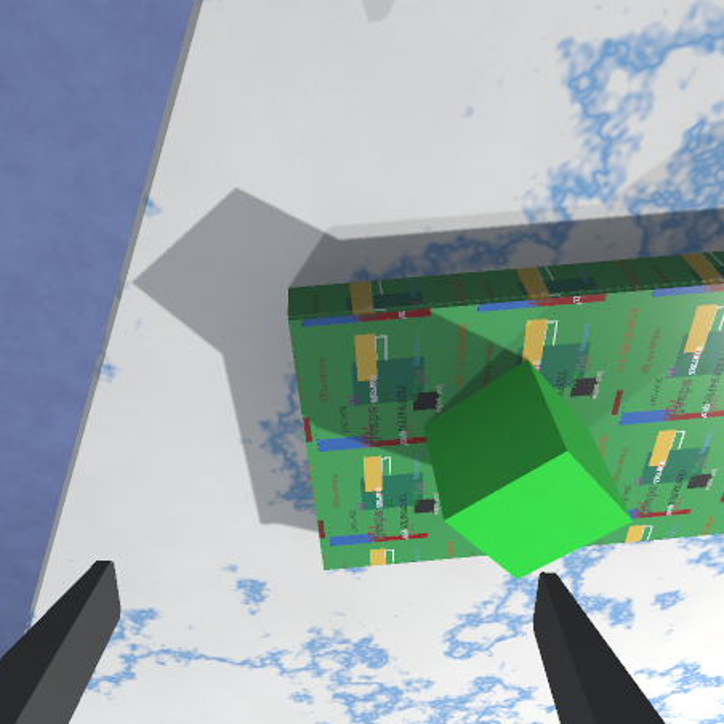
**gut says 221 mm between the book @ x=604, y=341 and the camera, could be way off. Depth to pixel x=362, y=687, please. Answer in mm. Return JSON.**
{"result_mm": 362}

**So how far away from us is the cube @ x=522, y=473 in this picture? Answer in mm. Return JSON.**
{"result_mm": 186}

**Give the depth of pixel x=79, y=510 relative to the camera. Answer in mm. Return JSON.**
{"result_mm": 262}

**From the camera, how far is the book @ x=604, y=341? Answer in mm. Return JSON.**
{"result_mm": 211}

